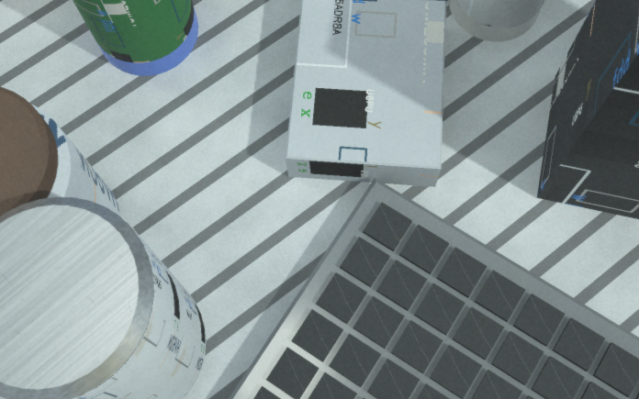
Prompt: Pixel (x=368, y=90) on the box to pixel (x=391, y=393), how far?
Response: I get 13.4cm.

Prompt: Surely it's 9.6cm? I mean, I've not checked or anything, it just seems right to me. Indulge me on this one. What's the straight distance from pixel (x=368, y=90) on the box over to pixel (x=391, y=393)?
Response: Just about 13.4cm.

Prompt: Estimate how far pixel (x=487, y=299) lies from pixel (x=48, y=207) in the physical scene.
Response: Around 19cm, point to point.

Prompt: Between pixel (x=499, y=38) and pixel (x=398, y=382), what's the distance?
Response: It comes to 17.7cm.

